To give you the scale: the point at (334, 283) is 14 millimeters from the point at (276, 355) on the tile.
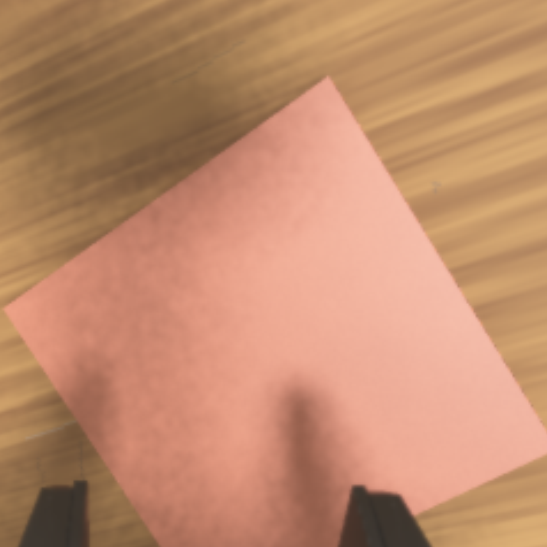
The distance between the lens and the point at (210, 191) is 130 millimeters.
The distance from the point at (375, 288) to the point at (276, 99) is 32 millimeters.
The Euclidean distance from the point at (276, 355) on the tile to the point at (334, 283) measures 14 millimeters.
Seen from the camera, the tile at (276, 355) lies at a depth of 131 millimeters.
